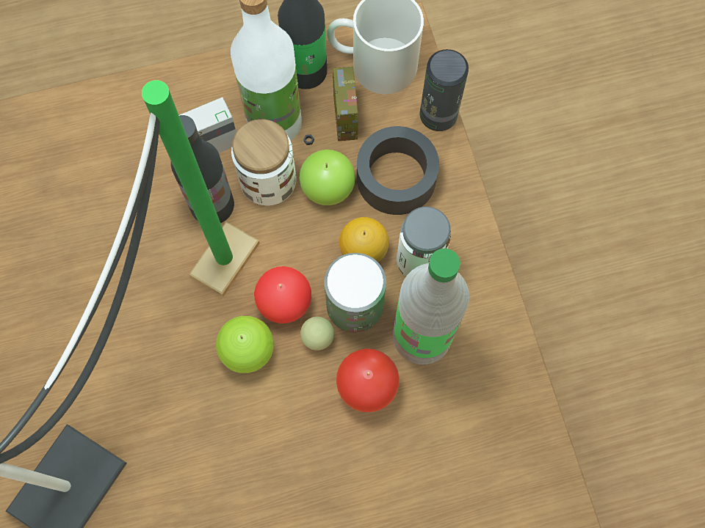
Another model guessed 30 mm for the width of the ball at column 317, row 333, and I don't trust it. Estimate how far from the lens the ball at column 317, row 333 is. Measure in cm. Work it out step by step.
True size ≈ 4.1 cm
Edges: (300, 333), (333, 333)
Apparent size = 333 − 300 = 33 px
Focal length ≈ 910 px
Depth = focal length × true size / apparent size = 910 × 4.1 / 33 = 113.1 cm
